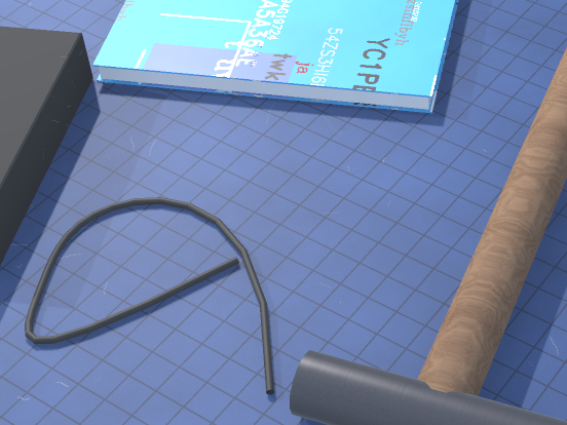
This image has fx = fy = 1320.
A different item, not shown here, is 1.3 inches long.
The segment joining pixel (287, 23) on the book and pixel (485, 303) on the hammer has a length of 9 inches.
